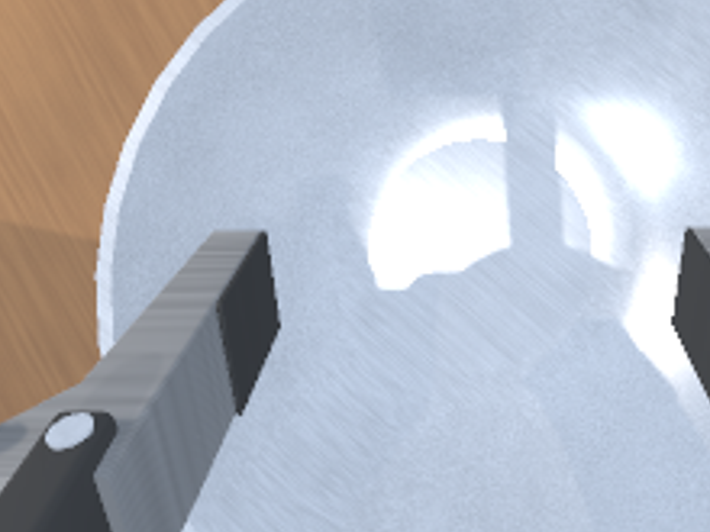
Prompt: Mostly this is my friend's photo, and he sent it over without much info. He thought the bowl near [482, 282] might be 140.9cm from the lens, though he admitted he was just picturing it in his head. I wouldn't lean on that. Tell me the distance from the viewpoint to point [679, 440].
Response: 14.4cm.

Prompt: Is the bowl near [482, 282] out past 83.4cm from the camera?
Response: No.

